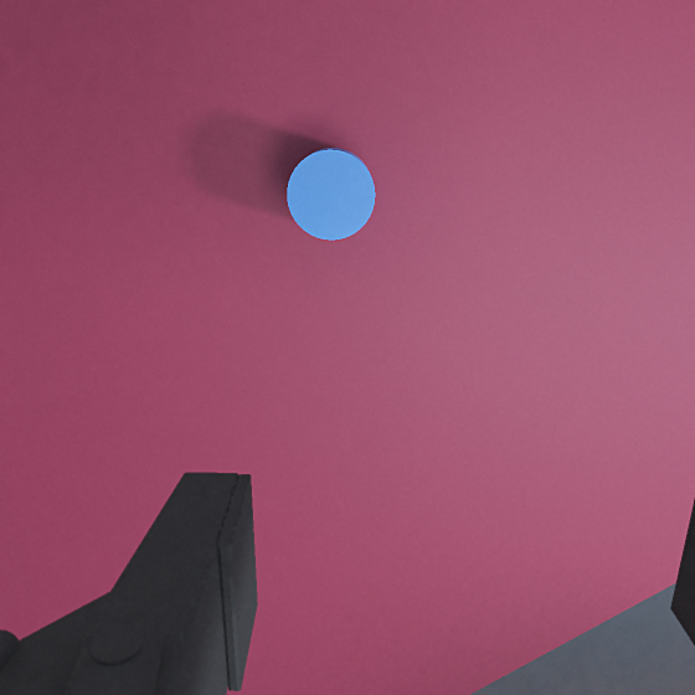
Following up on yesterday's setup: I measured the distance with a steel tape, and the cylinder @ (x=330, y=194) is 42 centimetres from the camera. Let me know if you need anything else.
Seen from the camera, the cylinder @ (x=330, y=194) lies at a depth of 42 centimetres.
